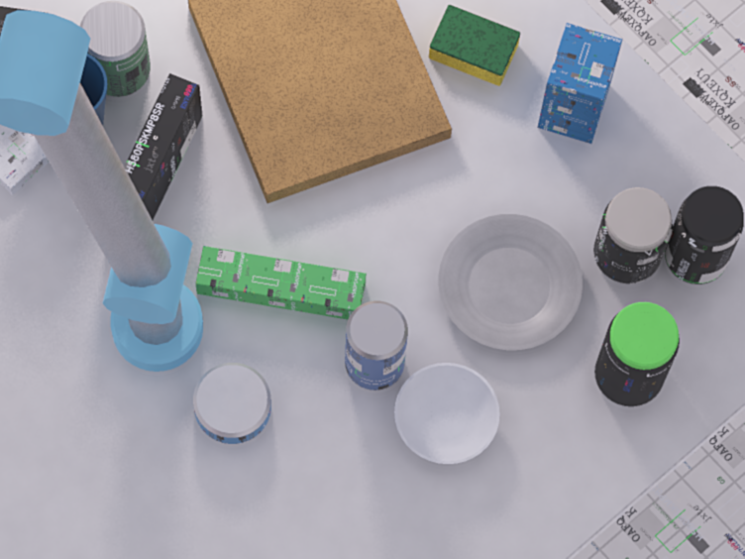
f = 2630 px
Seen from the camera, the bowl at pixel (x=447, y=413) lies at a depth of 2.88 meters.
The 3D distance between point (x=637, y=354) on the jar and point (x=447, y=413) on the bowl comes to 0.24 meters.
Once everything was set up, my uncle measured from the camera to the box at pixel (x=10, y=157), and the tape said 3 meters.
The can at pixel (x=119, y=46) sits 2.95 meters from the camera.
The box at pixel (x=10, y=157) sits 3 meters from the camera.
